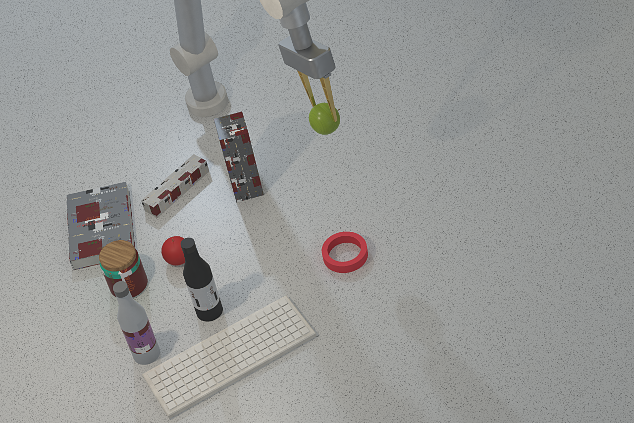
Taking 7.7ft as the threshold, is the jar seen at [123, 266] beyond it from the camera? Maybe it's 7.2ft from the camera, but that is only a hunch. yes
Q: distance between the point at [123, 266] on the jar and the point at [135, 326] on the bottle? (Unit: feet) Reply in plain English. I'd say 0.6ft.
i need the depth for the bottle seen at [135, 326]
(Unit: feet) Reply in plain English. It's about 8.9ft away.
